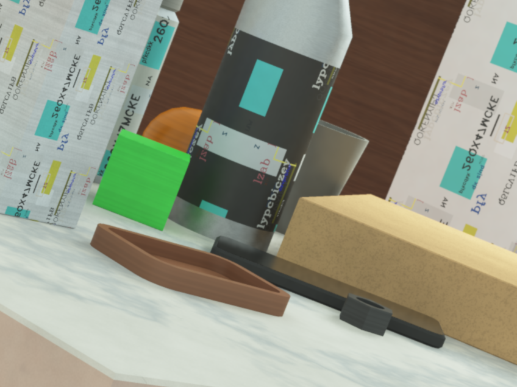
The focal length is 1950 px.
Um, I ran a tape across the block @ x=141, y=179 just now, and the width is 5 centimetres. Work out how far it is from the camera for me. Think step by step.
True size ≈ 5.0 cm (given)
Edges: (107, 166), (177, 193)
Size in pixels = √((177 − 107)² + (193 − 166)²) = 75 px
Distance = focal length × true size / size in pixels = 1950 × 5.0 / 75 = 130.0 cm
